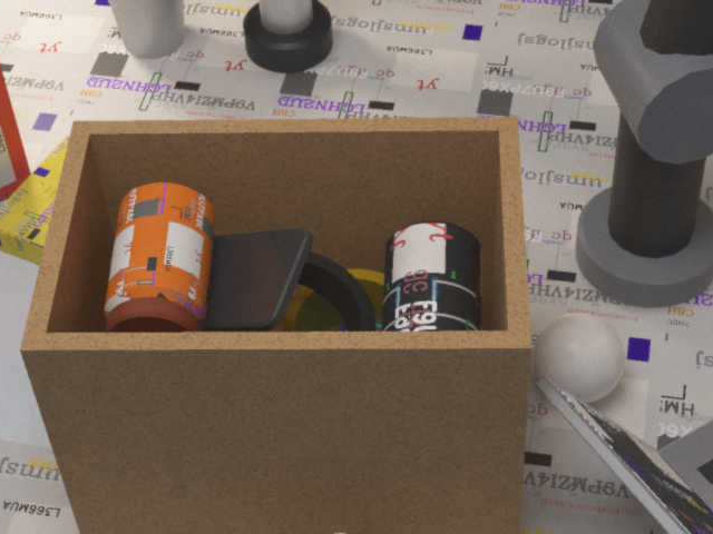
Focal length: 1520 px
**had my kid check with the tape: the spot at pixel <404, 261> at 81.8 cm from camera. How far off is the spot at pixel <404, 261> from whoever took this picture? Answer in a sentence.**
The distance from the camera to the spot at pixel <404, 261> is 81.8 cm.

